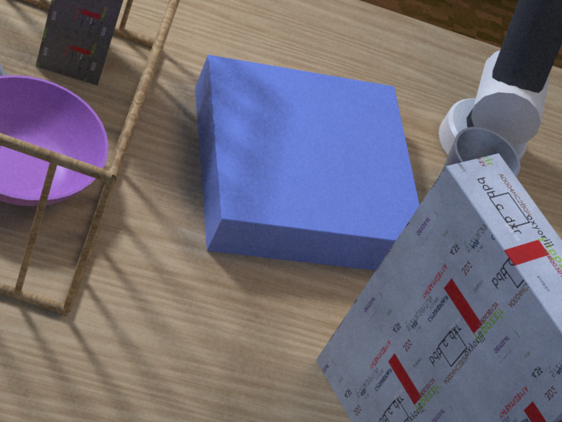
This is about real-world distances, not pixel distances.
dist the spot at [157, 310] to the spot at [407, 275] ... 10.3 in
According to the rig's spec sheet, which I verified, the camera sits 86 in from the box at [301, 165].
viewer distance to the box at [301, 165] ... 86 in
